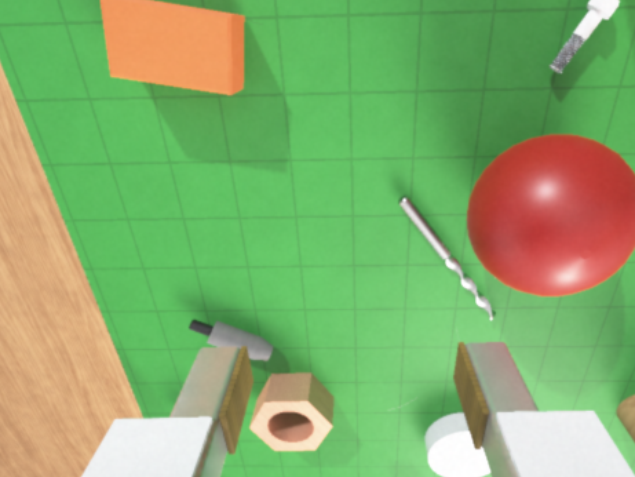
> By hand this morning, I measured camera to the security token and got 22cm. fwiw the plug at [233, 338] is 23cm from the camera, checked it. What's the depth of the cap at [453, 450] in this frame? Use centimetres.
around 25cm
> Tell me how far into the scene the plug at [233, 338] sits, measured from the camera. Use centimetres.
23cm
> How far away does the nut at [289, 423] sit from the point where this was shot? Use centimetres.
around 26cm
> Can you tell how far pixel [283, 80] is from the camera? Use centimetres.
around 18cm
